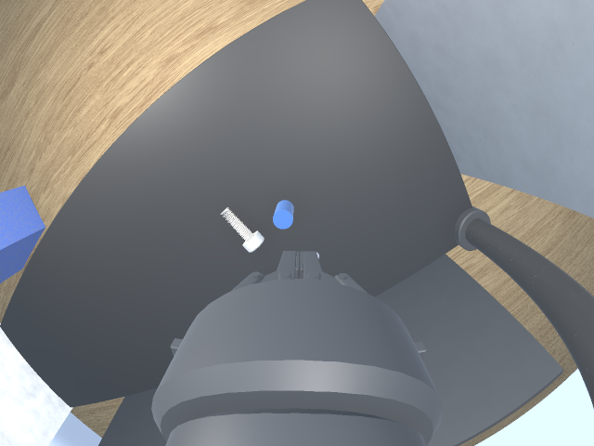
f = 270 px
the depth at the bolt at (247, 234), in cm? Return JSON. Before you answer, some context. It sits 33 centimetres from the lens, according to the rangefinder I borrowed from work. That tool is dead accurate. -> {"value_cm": 33}
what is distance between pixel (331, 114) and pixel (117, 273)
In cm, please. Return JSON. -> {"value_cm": 41.3}
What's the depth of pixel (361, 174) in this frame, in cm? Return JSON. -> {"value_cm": 32.5}
